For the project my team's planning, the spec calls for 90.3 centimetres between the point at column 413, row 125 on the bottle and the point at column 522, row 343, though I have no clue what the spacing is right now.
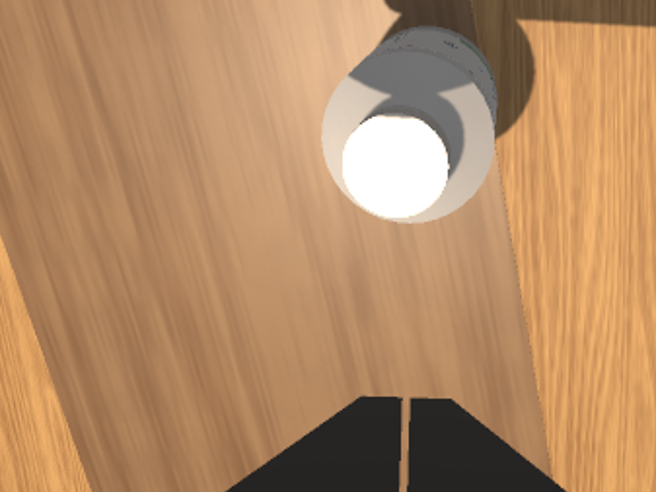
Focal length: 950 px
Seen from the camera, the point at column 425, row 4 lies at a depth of 36.1 centimetres.
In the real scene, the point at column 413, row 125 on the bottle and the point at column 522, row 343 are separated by 16.7 centimetres, point to point.
